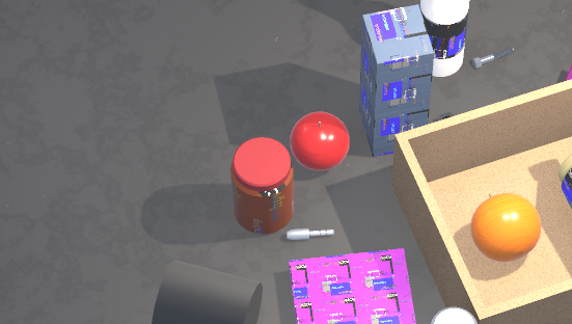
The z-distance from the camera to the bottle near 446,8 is 246 cm.
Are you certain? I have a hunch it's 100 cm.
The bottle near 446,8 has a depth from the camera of 246 cm.
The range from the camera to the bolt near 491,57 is 259 cm.
